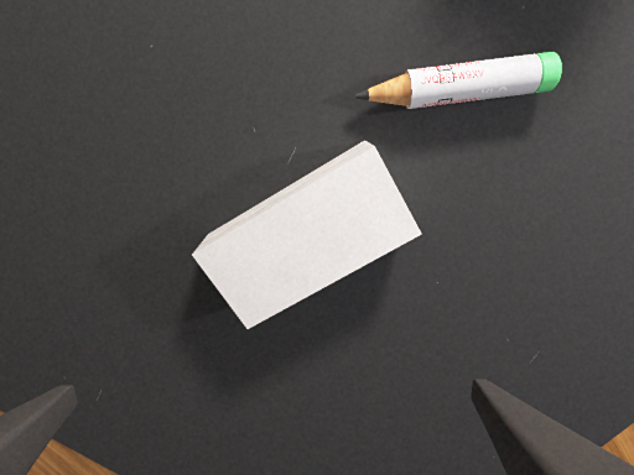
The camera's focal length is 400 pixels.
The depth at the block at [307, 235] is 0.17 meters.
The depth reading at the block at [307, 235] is 0.17 meters.
